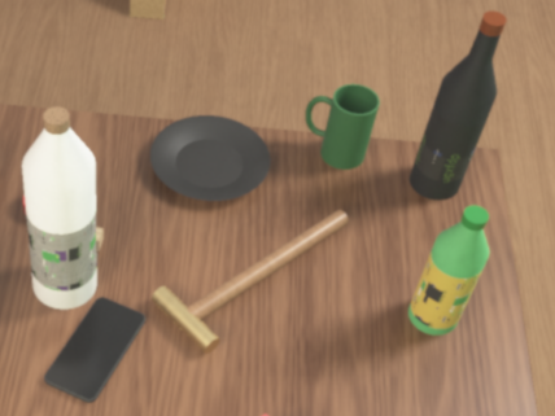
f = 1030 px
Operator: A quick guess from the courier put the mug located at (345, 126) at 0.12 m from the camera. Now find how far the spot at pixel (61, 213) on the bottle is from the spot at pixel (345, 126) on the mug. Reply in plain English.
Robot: The 3D distance between the spot at pixel (345, 126) on the mug and the spot at pixel (61, 213) on the bottle comes to 0.5 m.
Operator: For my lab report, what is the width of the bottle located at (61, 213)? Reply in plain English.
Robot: Edge to edge, the bottle located at (61, 213) spans 0.08 m.
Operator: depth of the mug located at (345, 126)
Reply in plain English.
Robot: The distance between the lens and the mug located at (345, 126) is 1.5 m.
